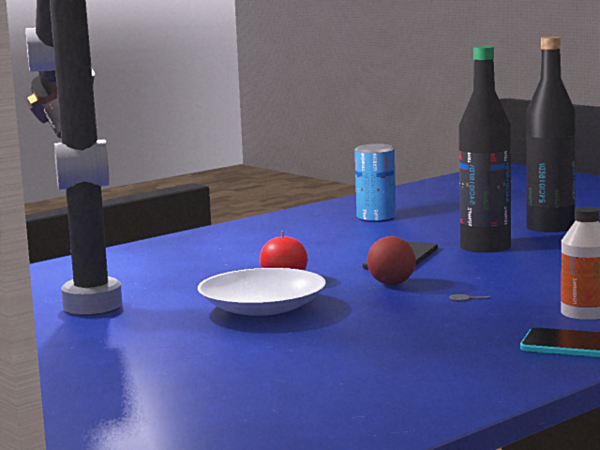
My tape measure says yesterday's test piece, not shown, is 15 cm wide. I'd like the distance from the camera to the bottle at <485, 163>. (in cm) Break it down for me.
Physical size ~ 30.4 cm
Opposite edges: (484, 46), (484, 252)
Apparent size = 252 - 46 = 206 px
Focal length ~ 1320 px
Distance = focal length * physical size / apparent size = 1320 * 30.4 / 206 = 194.8 cm
